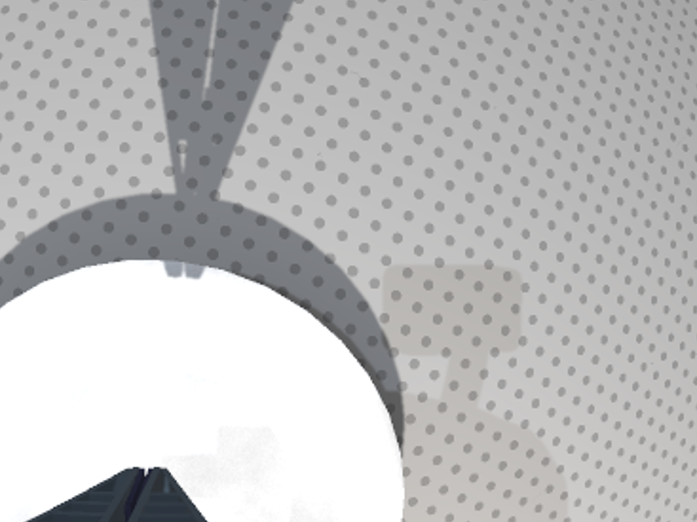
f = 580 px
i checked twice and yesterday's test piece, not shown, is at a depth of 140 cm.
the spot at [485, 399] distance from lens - 25 cm.
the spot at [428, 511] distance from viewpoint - 24 cm.
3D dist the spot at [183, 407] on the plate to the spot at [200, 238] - 7 cm.
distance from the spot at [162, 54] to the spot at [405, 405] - 18 cm.
